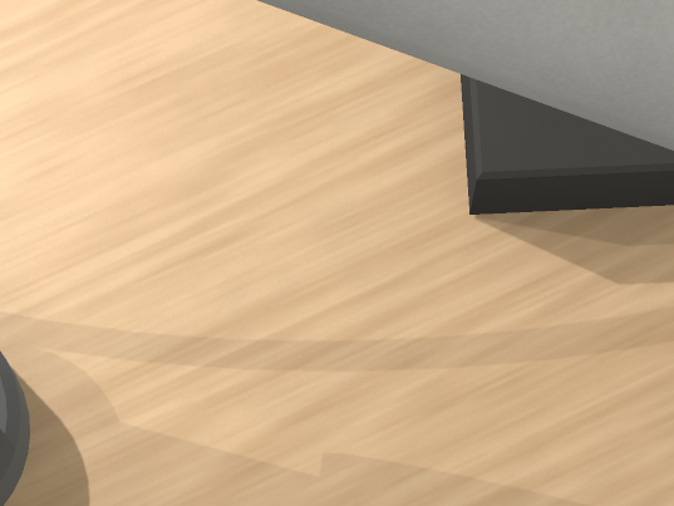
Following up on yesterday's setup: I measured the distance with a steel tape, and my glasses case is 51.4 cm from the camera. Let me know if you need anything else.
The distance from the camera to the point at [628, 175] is 82.9 cm.
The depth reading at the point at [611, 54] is 31.4 cm.
